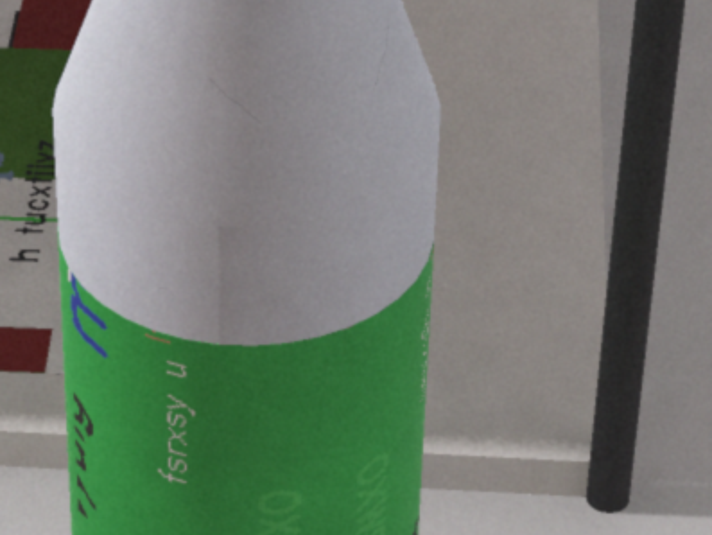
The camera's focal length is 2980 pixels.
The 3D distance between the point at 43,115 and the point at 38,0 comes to 47 millimeters.
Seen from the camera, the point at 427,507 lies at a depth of 593 millimeters.
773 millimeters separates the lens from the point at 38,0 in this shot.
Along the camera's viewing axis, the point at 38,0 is 773 millimeters out.
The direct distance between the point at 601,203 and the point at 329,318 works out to 230 millimeters.
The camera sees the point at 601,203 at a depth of 712 millimeters.
